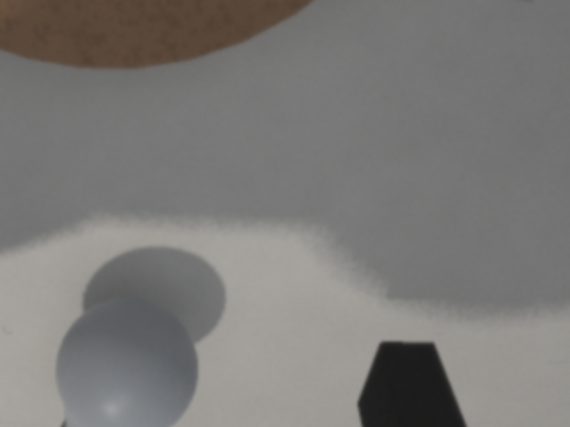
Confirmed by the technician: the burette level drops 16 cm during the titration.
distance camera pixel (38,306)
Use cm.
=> 12.9 centimeters or so.
